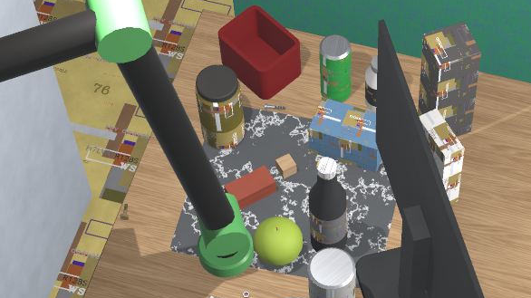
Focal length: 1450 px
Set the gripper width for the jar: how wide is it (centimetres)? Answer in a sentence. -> The span of the jar from edge to edge is 7 cm.
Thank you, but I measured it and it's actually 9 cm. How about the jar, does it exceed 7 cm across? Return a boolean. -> True
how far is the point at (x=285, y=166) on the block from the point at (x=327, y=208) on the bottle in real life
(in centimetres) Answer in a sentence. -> As the crow flies, the point at (x=327, y=208) on the bottle to the point at (x=285, y=166) on the block is 27 cm.
